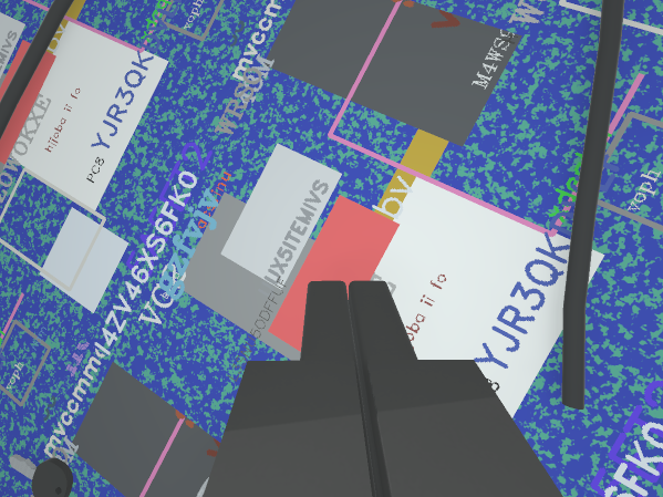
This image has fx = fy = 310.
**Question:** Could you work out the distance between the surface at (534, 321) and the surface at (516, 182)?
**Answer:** about 5.9 cm

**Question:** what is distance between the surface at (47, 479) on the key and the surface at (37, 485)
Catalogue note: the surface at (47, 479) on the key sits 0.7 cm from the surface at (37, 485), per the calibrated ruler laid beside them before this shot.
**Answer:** 0.7 cm

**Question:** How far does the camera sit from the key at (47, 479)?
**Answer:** about 15.1 cm

